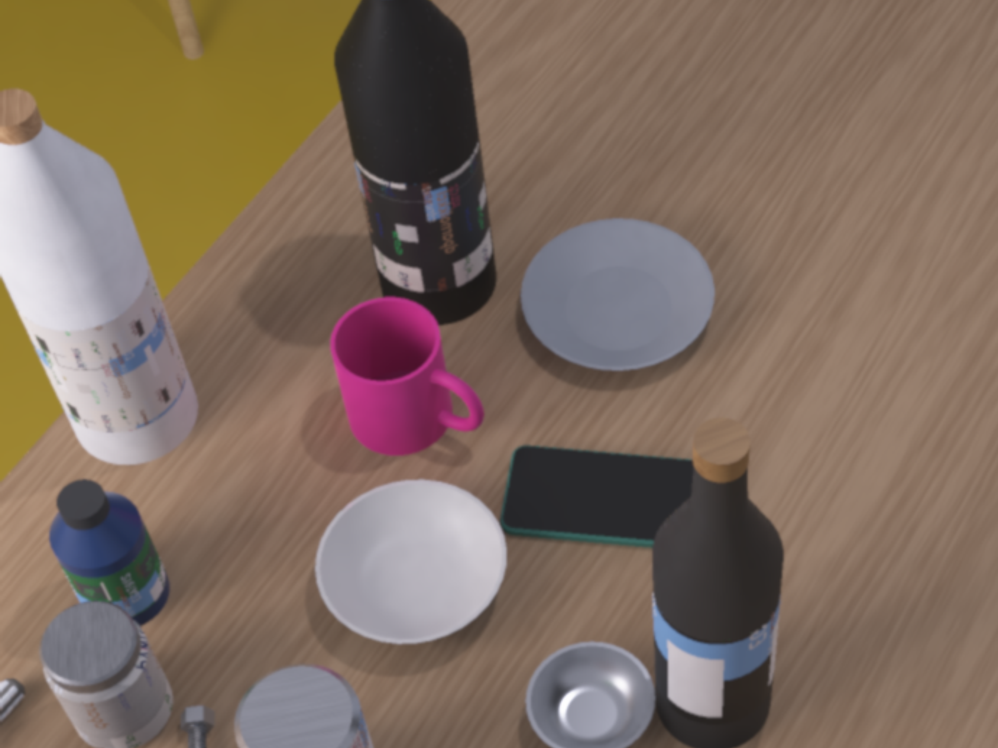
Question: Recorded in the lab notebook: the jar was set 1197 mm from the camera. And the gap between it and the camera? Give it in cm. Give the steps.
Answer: Depth ≈ 119.7 cm (as stated)
No estimate is needed, so the answer is 119.7 cm.
